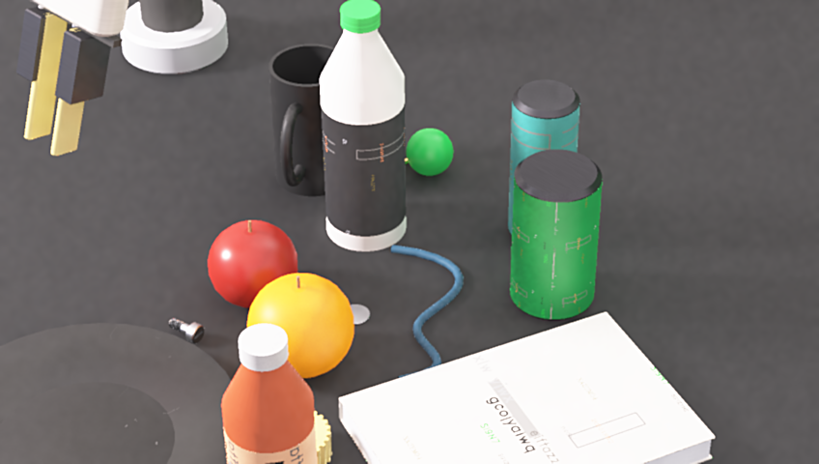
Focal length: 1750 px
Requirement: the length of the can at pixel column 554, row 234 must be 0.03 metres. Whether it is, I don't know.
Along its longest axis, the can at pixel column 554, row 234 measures 0.13 metres.
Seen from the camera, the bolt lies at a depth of 1.34 metres.
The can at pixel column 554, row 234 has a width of 0.06 metres.
